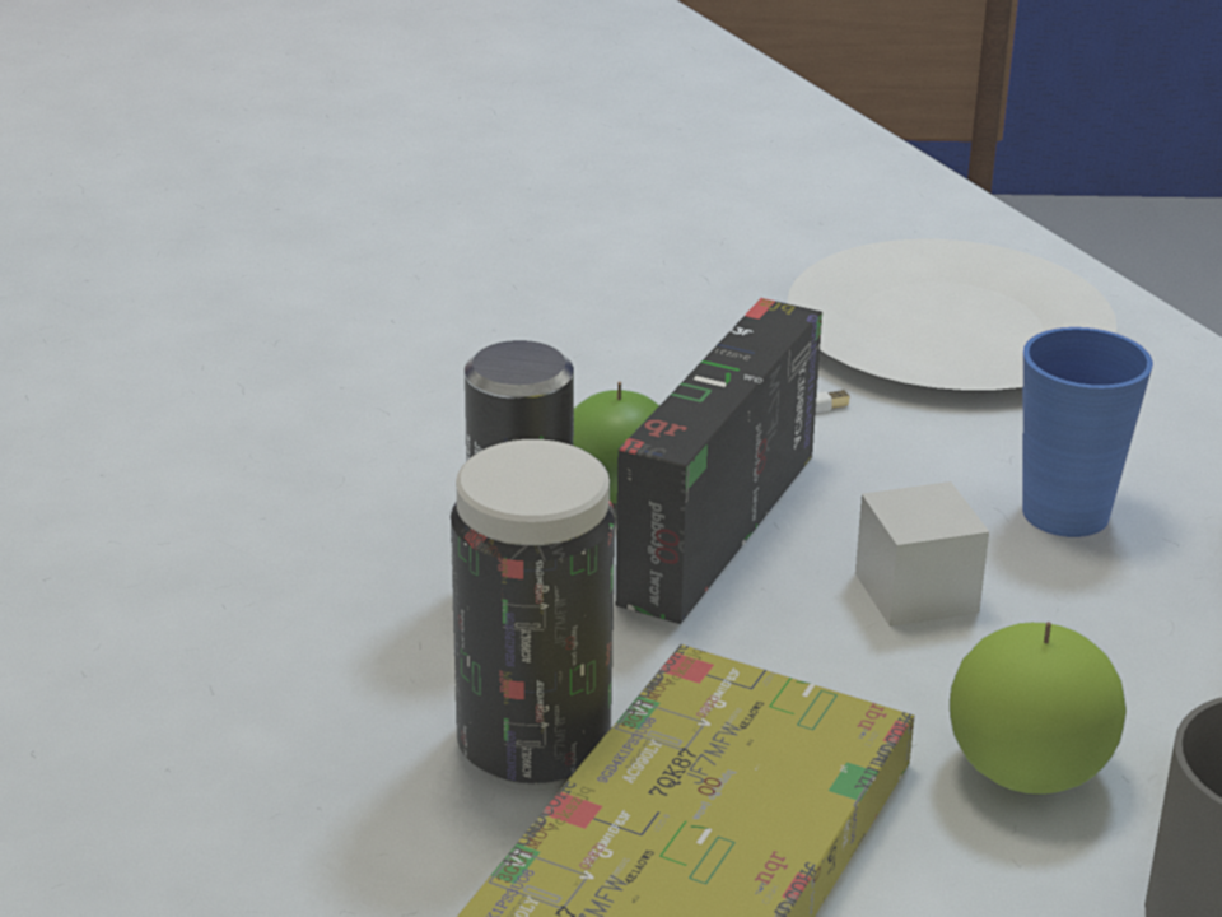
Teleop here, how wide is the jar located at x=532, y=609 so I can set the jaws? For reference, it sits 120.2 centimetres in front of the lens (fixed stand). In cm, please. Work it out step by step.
Depth = 120.2 cm (as stated)
Opposite edges: (453, 611), (612, 611)
Span in pixels = 612 - 453 = 159 px
Focal length ~ 2230 px
Real span = depth * span in pixels / focal length = 120.2 * 159 / 2230 = 8.6 cm
